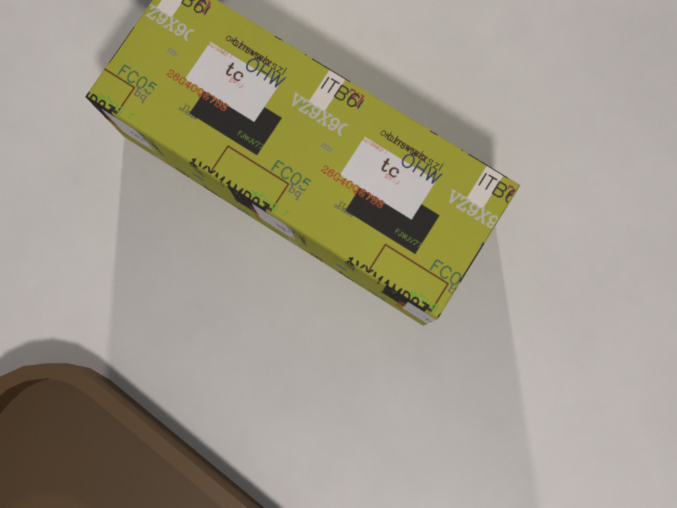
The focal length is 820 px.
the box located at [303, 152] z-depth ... 15 inches
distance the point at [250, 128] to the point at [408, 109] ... 4 inches
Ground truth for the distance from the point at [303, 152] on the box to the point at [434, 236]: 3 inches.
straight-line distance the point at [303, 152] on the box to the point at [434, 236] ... 3 inches
